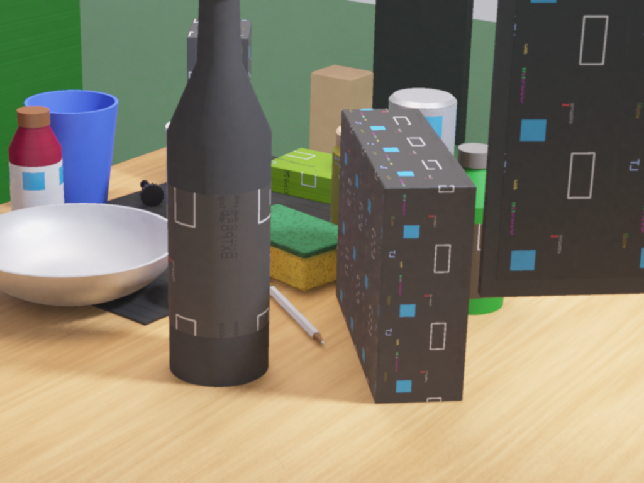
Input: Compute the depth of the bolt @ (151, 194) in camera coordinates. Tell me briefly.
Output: About 1421 mm.
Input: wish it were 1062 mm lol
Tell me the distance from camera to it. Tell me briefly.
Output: Depth: 1421 mm.
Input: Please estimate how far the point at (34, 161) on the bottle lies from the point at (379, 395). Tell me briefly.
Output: Roughly 451 mm.
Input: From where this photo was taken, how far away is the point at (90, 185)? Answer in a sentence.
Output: Its depth is about 1391 mm.
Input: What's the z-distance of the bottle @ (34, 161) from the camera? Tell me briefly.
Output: Maybe 1306 mm.
